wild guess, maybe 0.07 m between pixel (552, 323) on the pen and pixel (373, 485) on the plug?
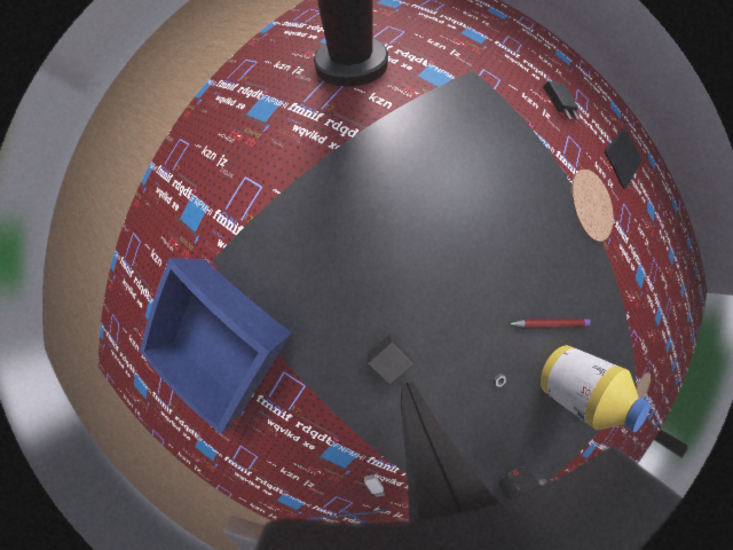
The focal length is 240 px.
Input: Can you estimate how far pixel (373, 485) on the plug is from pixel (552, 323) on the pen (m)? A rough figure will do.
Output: 0.29 m
